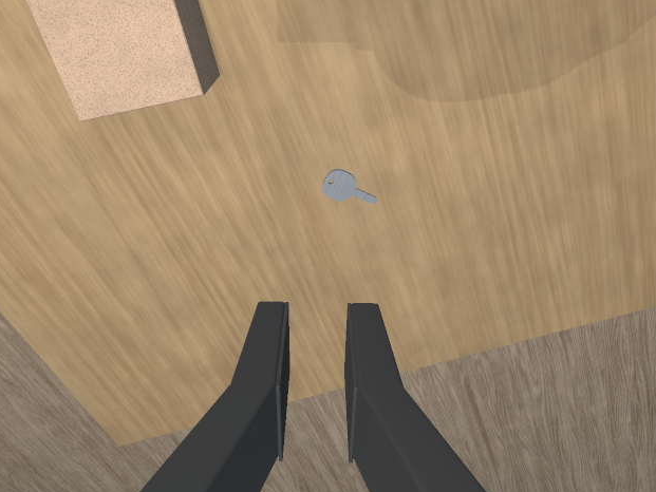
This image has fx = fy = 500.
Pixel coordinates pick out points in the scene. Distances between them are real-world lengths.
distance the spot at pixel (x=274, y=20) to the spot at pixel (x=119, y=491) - 180.5 centimeters
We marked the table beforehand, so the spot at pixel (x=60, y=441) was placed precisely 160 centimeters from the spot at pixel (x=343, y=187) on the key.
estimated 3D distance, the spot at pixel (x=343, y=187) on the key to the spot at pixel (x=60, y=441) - 160 centimeters
